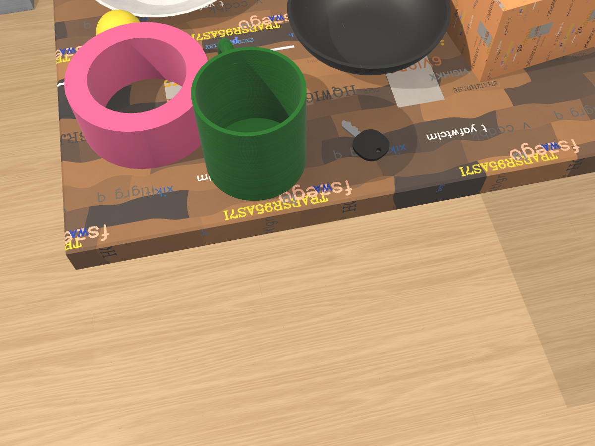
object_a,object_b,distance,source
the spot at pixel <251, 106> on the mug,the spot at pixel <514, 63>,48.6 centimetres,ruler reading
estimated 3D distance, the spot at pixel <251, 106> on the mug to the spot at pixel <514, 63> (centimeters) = 48.6
